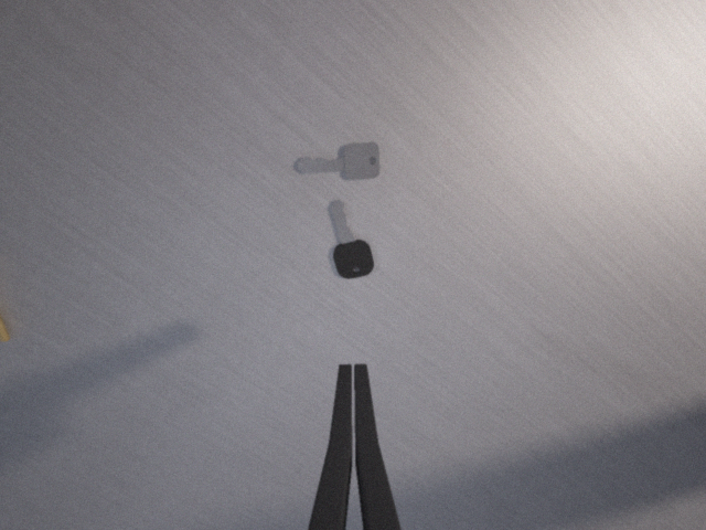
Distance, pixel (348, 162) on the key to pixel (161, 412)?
228 mm
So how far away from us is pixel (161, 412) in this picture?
249 mm
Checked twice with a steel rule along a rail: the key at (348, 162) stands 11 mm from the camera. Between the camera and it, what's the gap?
Roughly 176 mm. The 11 mm figure must have the wrong number or unit.
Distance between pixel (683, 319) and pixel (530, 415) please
110 mm
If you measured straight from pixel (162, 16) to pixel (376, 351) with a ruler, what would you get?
215 mm
